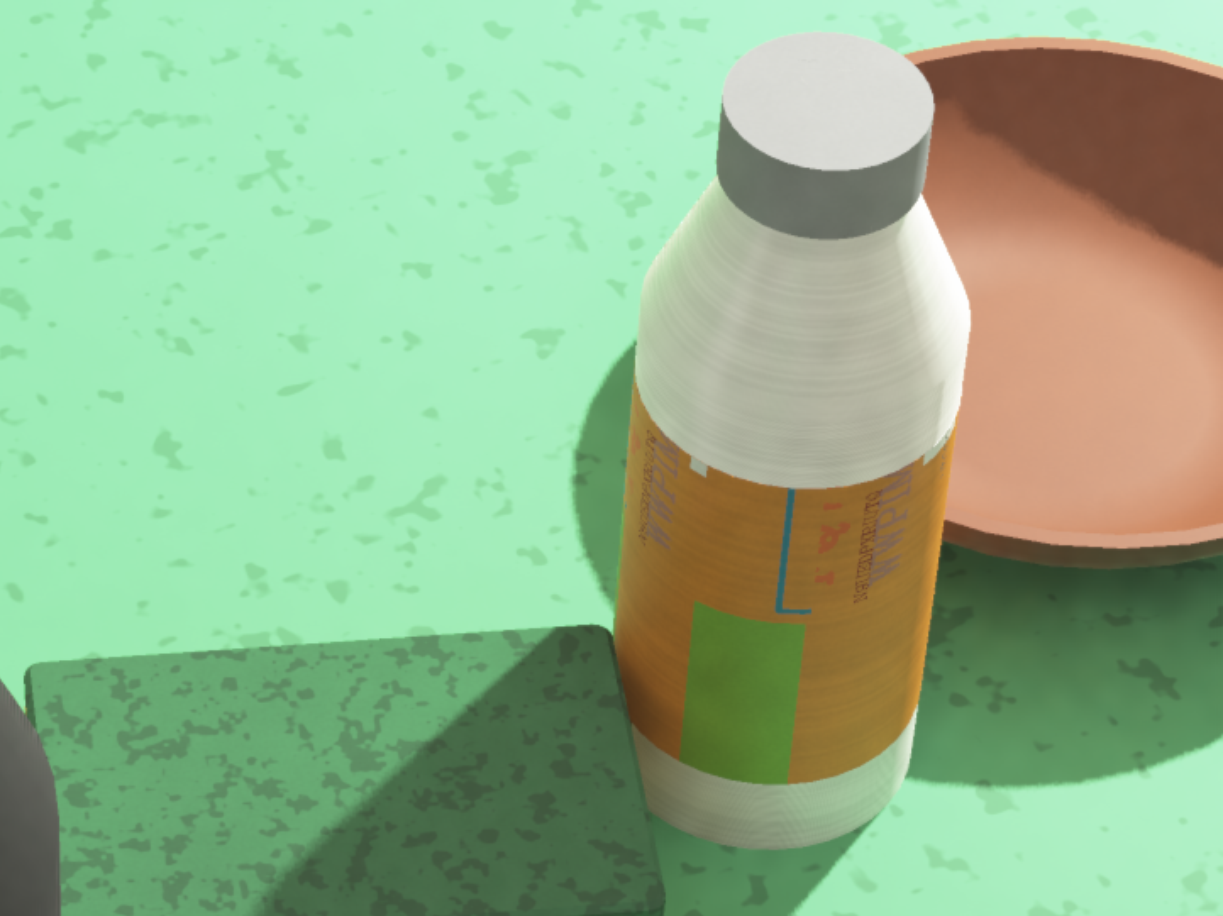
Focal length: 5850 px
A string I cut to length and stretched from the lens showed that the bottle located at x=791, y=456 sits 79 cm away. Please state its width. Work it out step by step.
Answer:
Distance ≈ 79.0 cm (given)
Edges: (631, 419), (951, 460)
Size in pixels = √((951 - 631)² + (460 - 419)²) = 323 px
True size = distance · size in pixels / focal length = 79.0 · 323 / 5850 = 4.4 cm
